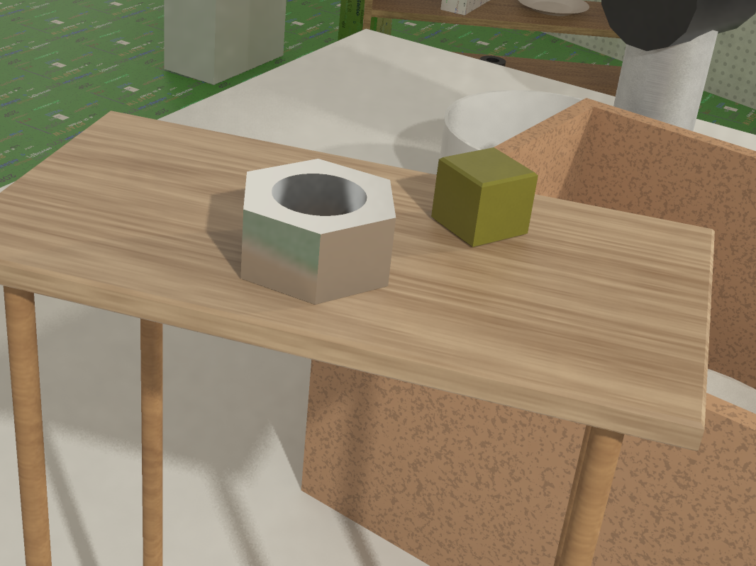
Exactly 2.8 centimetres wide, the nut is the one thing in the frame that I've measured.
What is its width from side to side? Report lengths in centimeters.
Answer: 2.8 centimetres
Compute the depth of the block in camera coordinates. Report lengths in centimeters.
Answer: 23.1 centimetres
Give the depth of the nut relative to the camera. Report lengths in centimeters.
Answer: 20.7 centimetres
